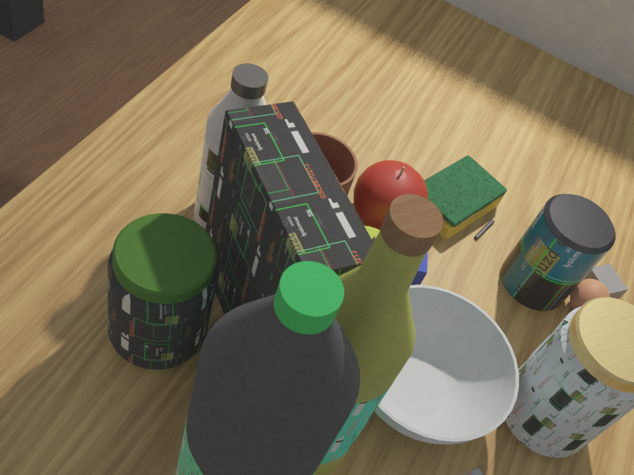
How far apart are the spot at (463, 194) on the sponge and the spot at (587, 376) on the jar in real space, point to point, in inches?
11.2 inches.
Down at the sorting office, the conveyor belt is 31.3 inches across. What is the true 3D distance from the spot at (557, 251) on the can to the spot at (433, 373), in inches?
6.5 inches.
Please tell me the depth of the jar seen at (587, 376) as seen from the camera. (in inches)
22.2 inches.
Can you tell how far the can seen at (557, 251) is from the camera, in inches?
27.1 inches.
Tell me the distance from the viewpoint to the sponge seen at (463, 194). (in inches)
31.5 inches.
